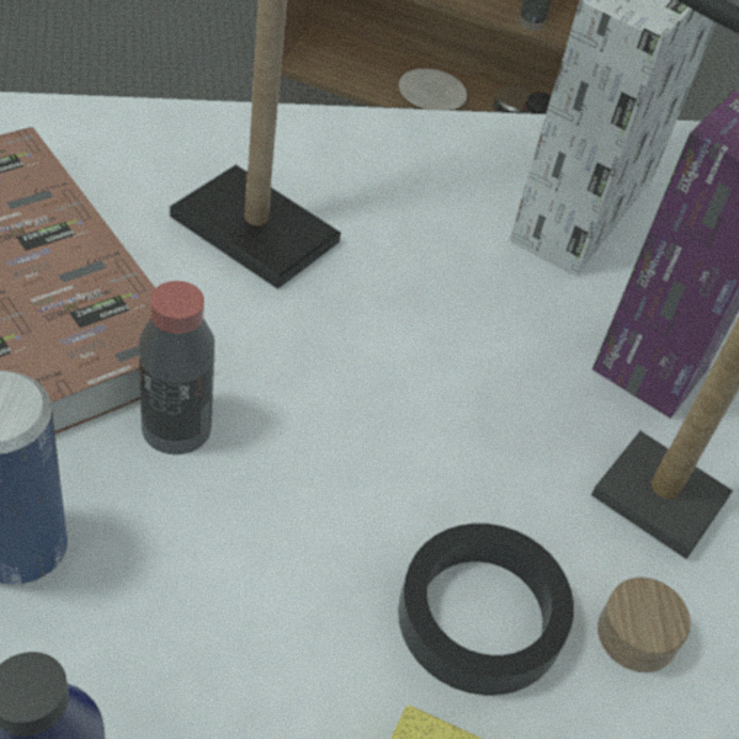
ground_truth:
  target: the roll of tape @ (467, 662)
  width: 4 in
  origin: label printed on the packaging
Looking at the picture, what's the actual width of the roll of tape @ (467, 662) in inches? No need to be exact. 4 in.
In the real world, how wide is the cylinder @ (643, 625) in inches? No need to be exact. Around 2 in.
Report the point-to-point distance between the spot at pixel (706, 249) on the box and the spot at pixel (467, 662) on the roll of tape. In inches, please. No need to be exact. Around 12 in.
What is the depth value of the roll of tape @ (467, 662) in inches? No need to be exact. Around 26 in.
